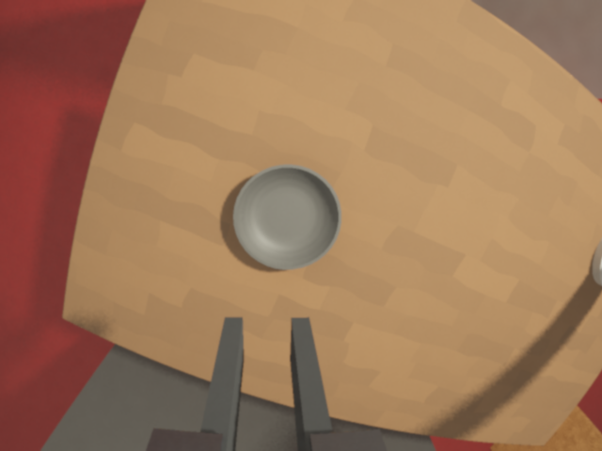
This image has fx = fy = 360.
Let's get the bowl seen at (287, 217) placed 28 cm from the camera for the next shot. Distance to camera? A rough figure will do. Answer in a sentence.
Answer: The camera sees the bowl seen at (287, 217) at a depth of 36 cm.
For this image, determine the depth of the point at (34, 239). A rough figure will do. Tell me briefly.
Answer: The scene depth at the point at (34, 239) is 126 cm.
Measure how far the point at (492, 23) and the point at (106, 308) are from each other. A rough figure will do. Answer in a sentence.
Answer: As the crow flies, the point at (492, 23) to the point at (106, 308) is 56 cm.
